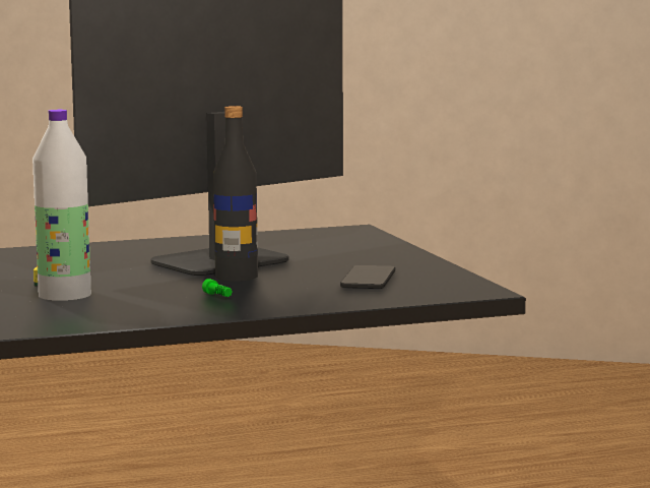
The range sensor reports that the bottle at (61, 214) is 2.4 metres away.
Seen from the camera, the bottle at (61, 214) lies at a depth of 2.4 metres.
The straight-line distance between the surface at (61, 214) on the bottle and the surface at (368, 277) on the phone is 0.5 metres.
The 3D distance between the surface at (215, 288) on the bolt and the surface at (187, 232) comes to 2.6 metres.
